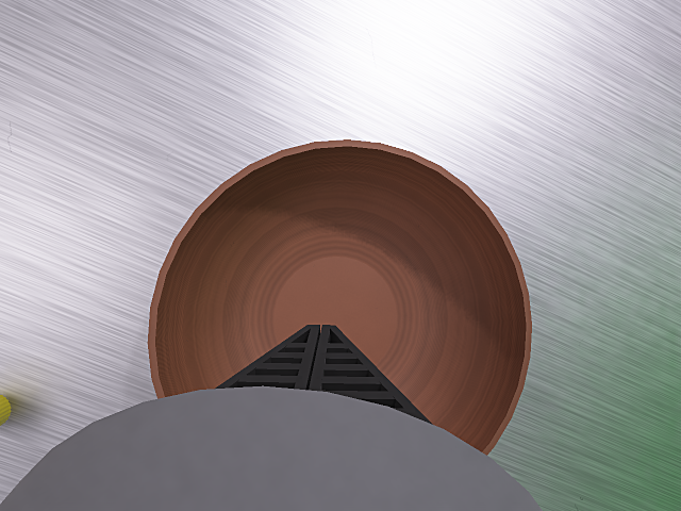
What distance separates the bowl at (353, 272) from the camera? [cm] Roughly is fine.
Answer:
Approx. 24 cm.
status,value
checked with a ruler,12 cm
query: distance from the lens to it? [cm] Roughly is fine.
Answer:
12 cm.
